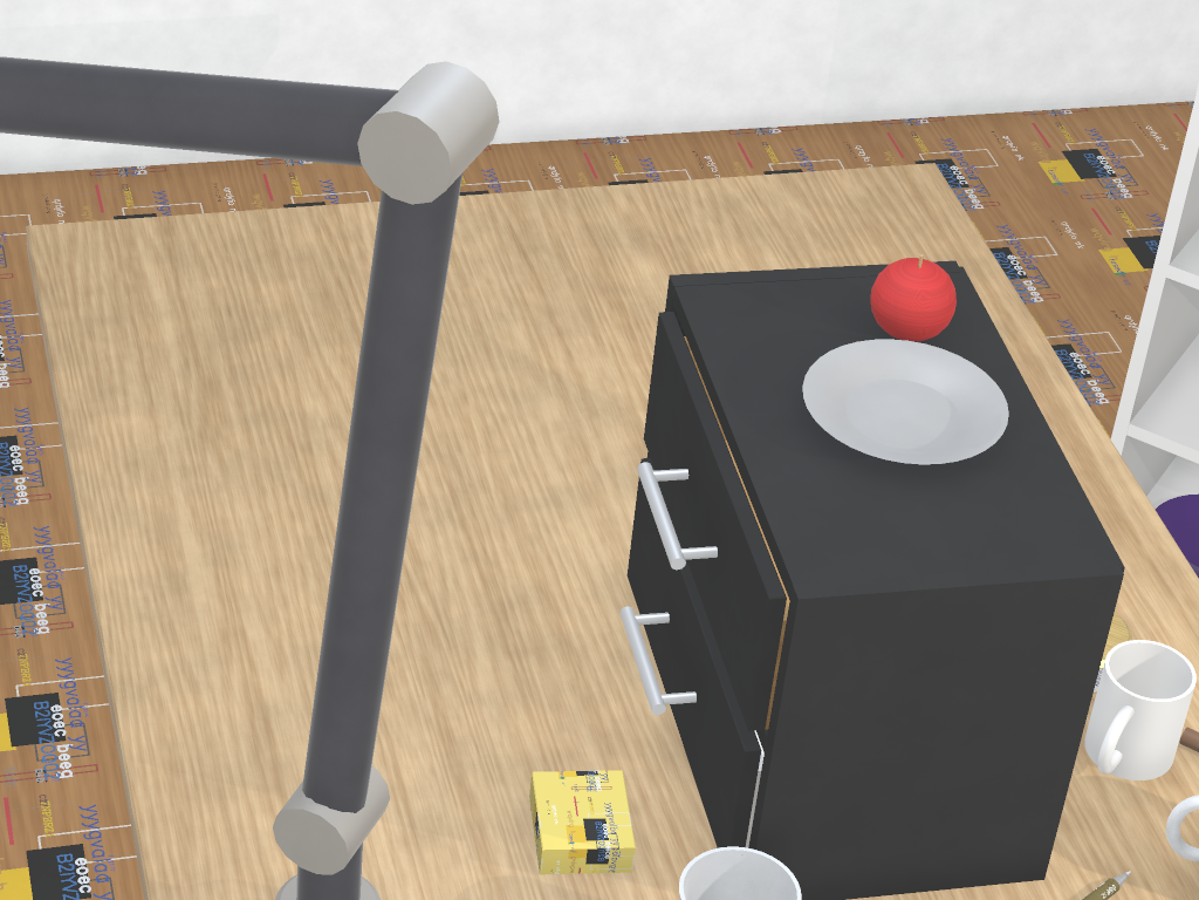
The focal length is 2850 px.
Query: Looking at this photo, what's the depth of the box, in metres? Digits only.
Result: 2.06
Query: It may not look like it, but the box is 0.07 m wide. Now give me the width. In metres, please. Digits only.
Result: 0.07
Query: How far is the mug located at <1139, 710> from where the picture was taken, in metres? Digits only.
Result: 2.12
